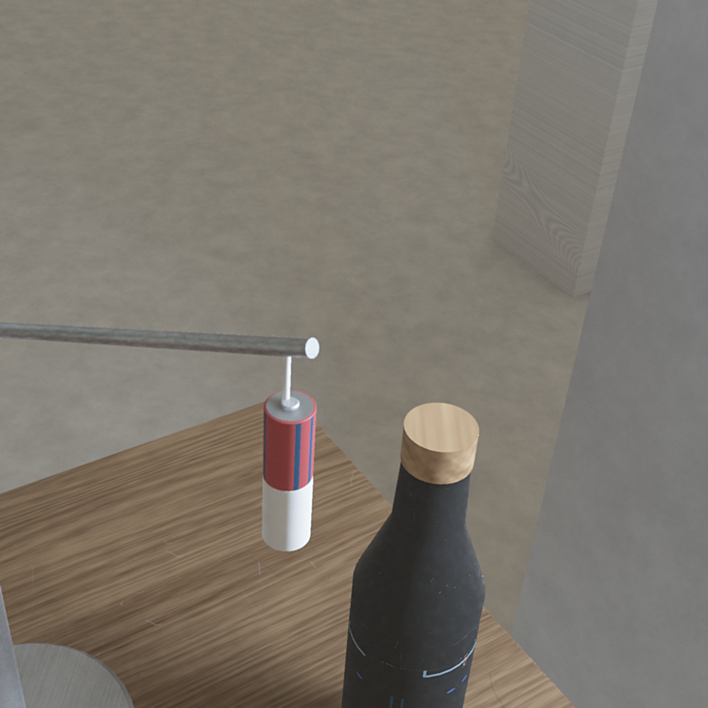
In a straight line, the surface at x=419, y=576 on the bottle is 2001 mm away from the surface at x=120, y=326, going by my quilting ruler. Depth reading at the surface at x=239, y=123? 3251 mm.
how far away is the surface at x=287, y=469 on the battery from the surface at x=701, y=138 640 mm.
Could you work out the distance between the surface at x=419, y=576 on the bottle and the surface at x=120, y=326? 2001 mm.
